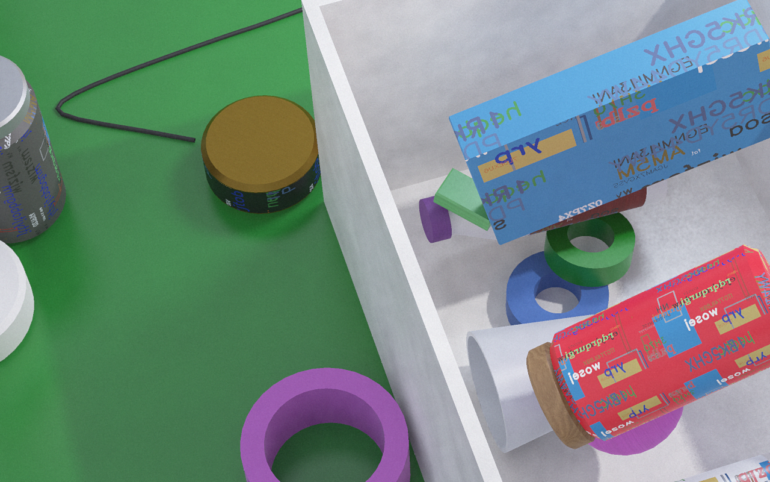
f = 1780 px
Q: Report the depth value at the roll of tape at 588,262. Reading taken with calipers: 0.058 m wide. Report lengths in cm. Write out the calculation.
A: True size ≈ 5.8 cm (your figure)
Edges: (548, 265), (635, 242)
Size in the image = sqrt((635 - 548)^2 + (265 - 242)^2) = 90 px
Depth = focal length * true size / size in the image = 1780 * 5.8 / 90 = 114.7 cm
